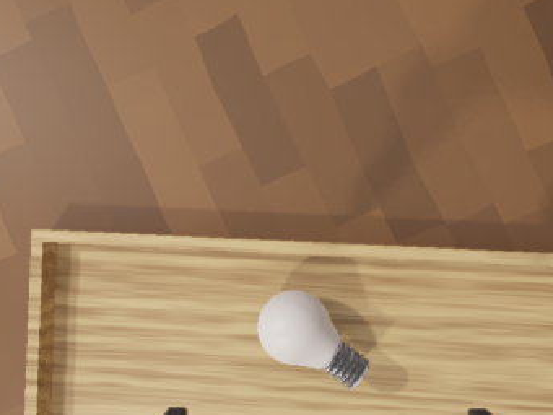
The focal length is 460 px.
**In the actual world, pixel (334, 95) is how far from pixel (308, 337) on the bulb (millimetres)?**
97 millimetres

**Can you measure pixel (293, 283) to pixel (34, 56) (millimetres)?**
144 millimetres

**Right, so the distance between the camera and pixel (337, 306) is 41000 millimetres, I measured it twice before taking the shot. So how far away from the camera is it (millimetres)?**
It looks closer to 181 millimetres, so I'd double-check that 41000 millimetres.

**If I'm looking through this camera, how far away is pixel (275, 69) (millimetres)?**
191 millimetres

